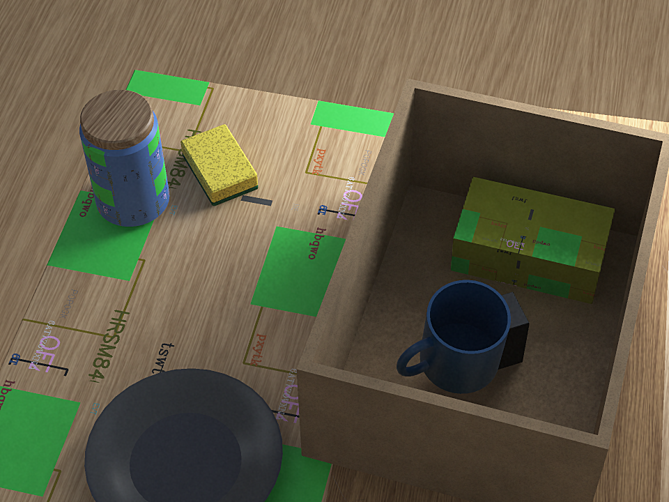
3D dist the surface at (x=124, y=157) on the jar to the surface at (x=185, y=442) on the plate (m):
0.32
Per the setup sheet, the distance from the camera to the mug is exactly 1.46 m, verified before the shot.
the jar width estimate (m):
0.09
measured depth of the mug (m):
1.46
